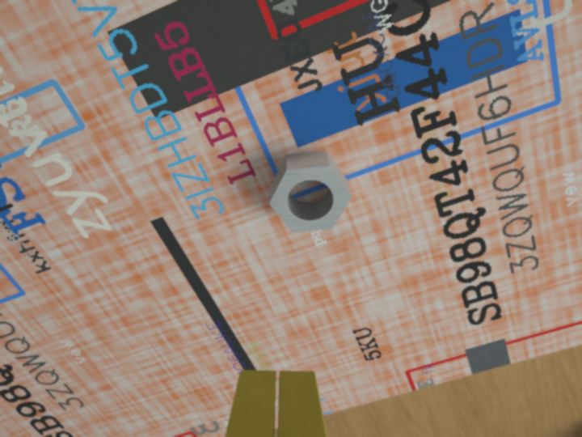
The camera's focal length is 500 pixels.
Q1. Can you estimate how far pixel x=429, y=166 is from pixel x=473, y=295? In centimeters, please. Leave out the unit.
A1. 8.6

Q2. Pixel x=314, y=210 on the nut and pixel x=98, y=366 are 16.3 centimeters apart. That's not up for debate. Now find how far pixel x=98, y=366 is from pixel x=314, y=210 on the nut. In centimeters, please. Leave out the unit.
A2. 16.3

